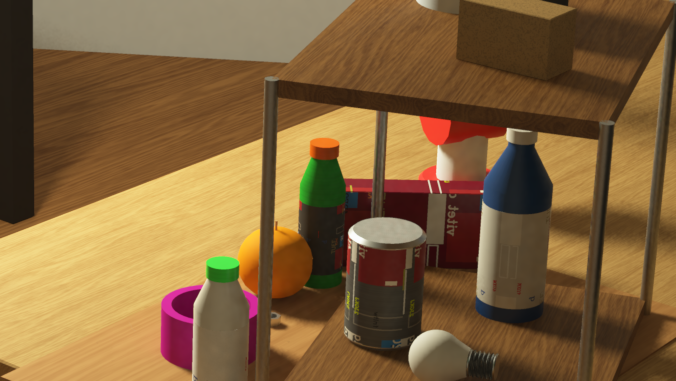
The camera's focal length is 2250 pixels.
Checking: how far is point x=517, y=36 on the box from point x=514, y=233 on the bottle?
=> 1 foot
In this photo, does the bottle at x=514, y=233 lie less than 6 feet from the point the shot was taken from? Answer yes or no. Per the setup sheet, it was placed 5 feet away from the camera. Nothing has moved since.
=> Yes
